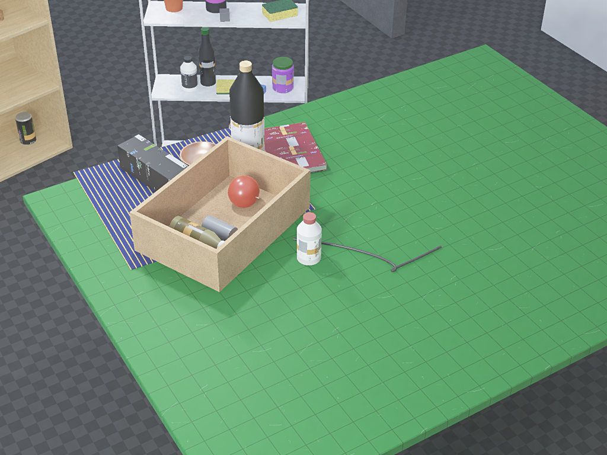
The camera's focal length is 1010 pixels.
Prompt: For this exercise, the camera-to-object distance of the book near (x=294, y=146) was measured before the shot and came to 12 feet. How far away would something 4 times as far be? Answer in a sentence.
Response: That comes to 48 feet.

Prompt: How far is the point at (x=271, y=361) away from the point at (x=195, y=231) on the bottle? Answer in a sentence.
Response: The point at (x=195, y=231) on the bottle and the point at (x=271, y=361) are 1.8 feet apart.

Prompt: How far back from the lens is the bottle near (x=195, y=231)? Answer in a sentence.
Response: The bottle near (x=195, y=231) sits 10.6 feet from the camera.

